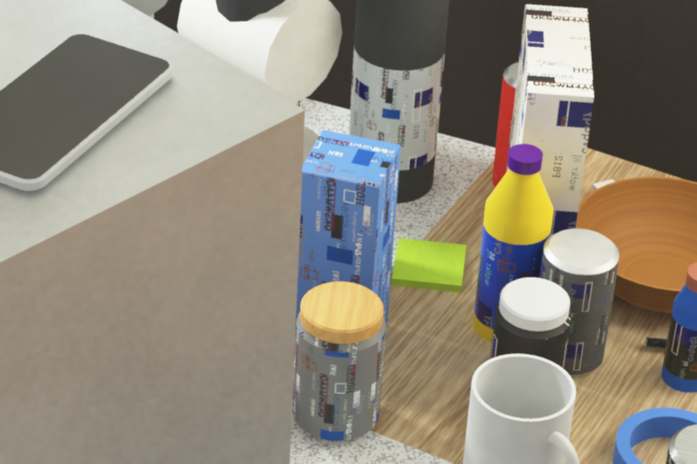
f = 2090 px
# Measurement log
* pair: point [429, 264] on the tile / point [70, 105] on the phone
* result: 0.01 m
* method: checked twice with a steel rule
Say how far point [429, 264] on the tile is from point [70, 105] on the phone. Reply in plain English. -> 0.01 m can't be right. It looks like about 0.76 m.
